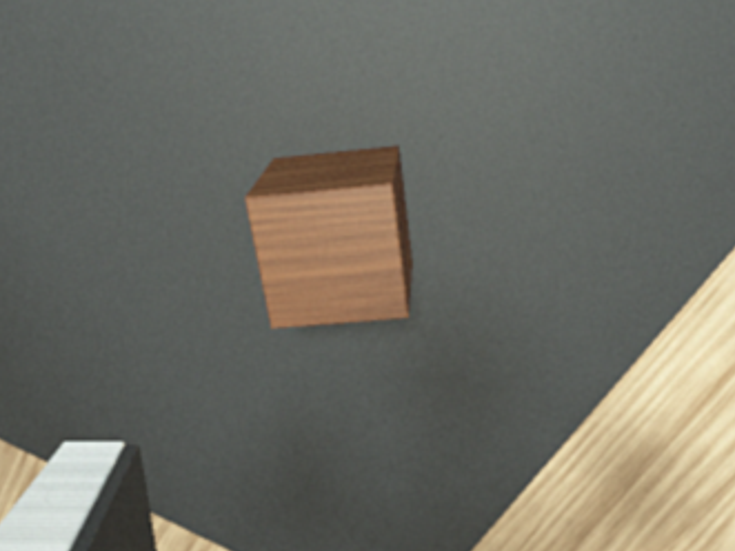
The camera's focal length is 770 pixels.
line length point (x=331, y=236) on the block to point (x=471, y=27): 7.7 centimetres.
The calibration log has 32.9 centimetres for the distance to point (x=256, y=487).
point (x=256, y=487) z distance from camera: 32.9 centimetres.
